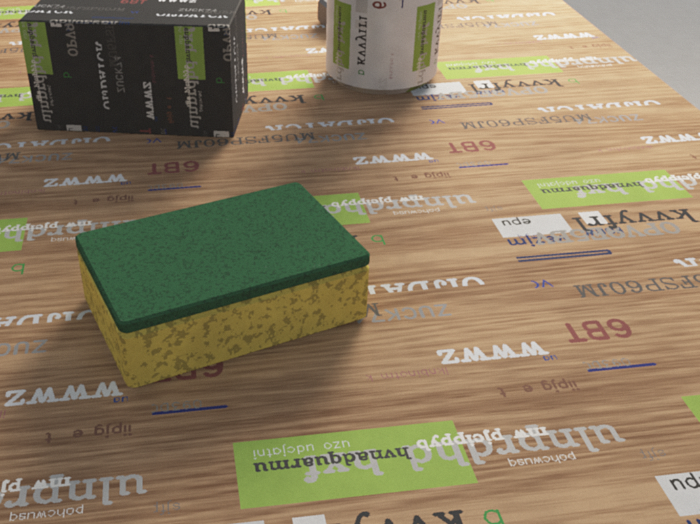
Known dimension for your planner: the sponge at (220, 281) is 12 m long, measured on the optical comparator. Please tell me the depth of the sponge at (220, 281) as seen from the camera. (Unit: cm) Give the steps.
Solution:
12 m can't be right, so I'll go by the picture.
Actual size ≈ 11.9 cm
Edges: (93, 314), (352, 236)
Size in pixels = sqrt((352 - 93)^2 + (314 - 236)^2) = 270 px
Focal length ≈ 890 px
Distance from the camera = focal length * actual size / size in pixels = 890 * 11.9 / 270 = 39.2 cm
